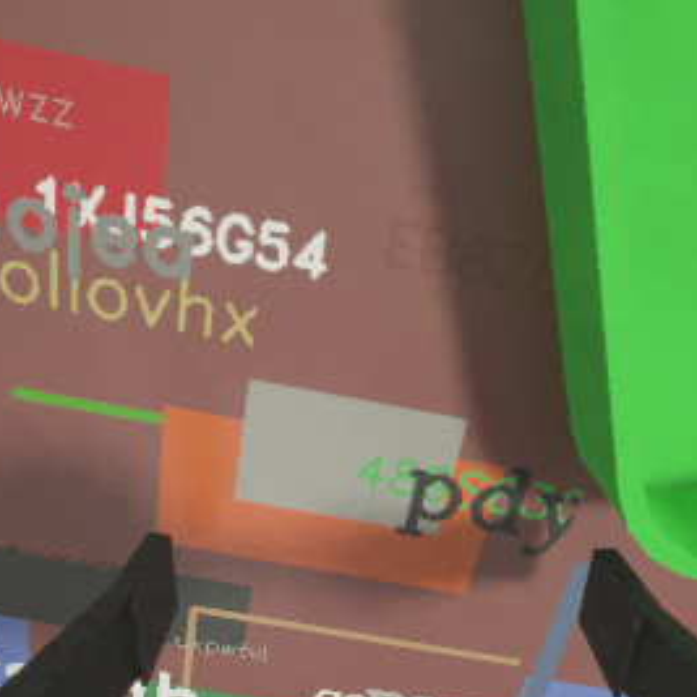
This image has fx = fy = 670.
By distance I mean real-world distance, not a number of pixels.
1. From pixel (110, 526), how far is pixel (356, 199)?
Approx. 114 mm.
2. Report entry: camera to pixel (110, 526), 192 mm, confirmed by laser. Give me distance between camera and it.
192 mm.
